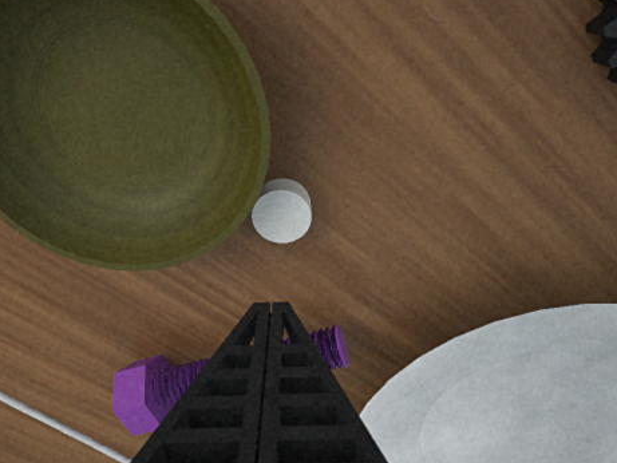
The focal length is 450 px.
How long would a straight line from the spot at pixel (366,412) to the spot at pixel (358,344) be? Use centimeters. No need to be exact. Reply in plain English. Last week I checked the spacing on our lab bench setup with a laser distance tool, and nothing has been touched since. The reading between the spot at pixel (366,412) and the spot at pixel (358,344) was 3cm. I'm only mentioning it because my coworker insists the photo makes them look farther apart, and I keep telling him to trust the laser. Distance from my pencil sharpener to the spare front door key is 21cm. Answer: It comes to 3cm.
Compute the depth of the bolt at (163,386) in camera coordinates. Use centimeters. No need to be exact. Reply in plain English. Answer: 19cm.
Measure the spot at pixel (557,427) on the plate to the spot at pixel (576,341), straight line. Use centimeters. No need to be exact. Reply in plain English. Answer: Straight line: 6cm.
